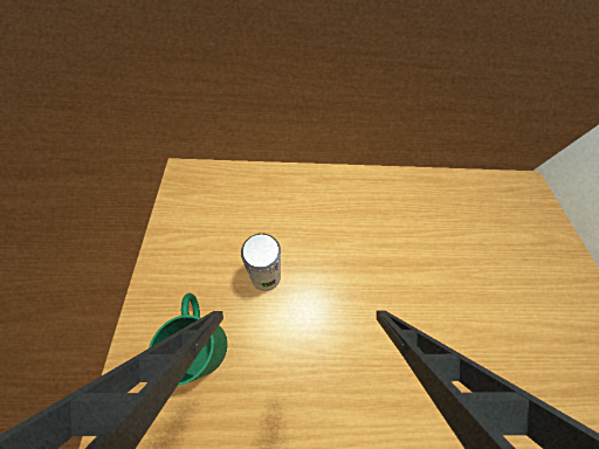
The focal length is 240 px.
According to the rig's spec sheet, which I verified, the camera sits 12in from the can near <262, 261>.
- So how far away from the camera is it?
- 12in.
